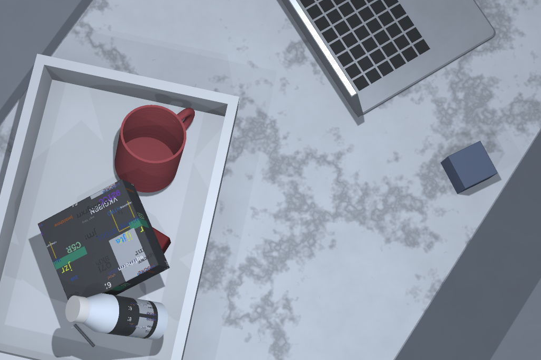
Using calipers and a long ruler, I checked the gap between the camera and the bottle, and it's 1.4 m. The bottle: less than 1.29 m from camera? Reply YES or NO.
NO
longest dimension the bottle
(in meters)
0.14 m
